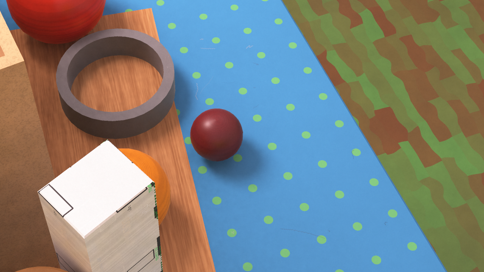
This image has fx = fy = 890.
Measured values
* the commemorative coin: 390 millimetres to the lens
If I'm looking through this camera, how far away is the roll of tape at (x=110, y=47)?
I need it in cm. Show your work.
Physical span ≈ 9.1 cm
Endpoints: (57, 89), (174, 78)
Span in pixels = sqrt((174 - 57)^2 + (89 - 78)^2) = 118 px
Depth = focal length * physical span / span in pixels = 890 * 9.1 / 118 = 68.6 cm
